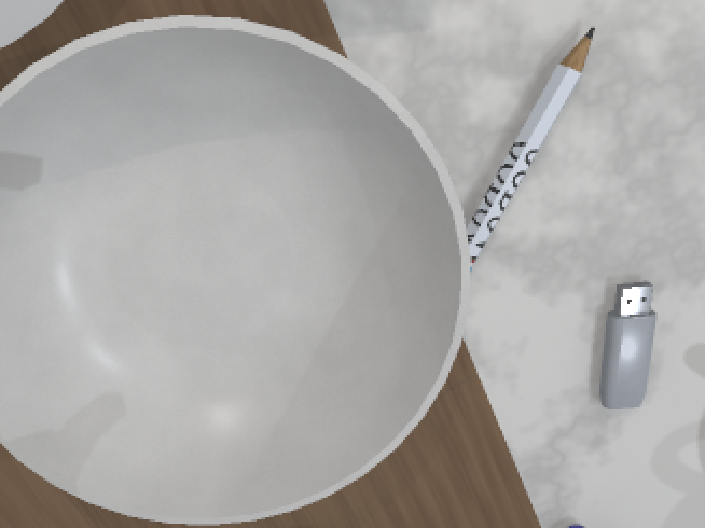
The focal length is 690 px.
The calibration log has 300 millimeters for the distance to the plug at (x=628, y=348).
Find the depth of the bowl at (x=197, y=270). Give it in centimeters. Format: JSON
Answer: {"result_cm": 26.1}
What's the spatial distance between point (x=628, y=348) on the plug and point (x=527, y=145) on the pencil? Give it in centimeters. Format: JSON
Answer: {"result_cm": 9.7}
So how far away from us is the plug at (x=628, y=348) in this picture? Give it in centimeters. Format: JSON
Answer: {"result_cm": 30}
